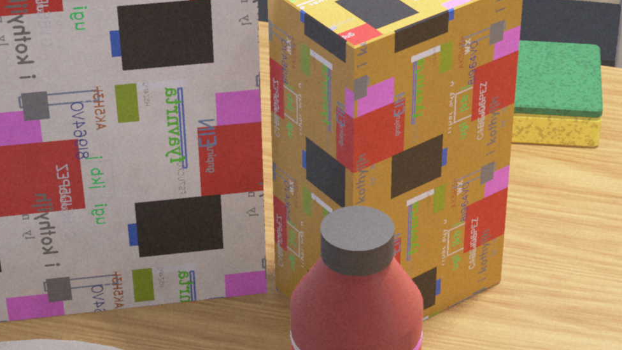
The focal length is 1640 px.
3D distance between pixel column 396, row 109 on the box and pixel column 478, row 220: 101 millimetres
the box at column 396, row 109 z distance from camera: 724 millimetres
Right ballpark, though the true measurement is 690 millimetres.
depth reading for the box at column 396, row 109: 690 millimetres
